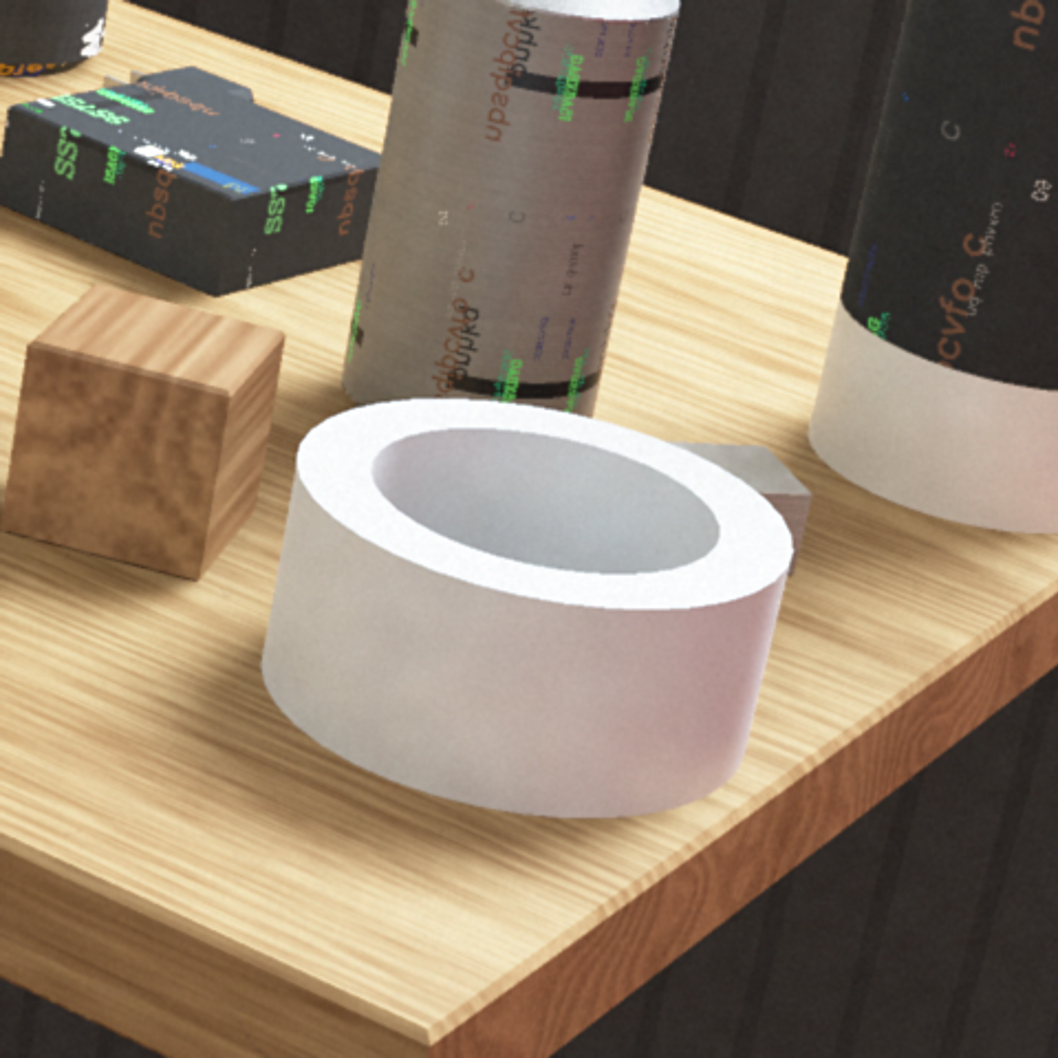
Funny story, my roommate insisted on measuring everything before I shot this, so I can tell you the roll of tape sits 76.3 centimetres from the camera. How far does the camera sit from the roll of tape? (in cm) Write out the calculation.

Depth: about 76.3 cm (your figure)
There's nothing to calculate: the depth is 76.3 cm.
